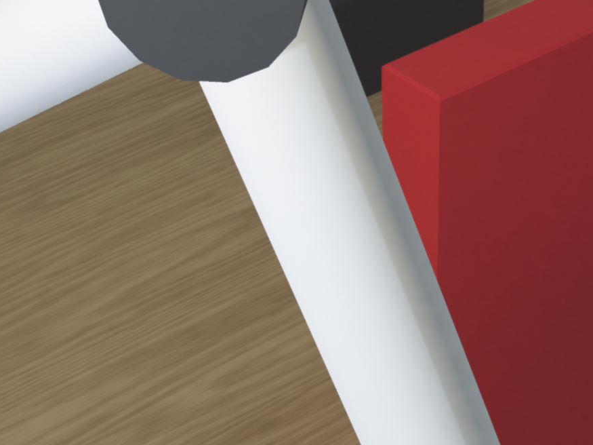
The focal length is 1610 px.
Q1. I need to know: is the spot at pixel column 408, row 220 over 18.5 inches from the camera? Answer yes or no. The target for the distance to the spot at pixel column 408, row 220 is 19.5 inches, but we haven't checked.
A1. yes

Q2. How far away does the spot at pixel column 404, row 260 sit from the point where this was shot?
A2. ~24.7 inches

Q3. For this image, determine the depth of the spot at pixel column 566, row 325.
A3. ~80.2 inches

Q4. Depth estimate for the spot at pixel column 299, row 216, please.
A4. ~23.8 inches

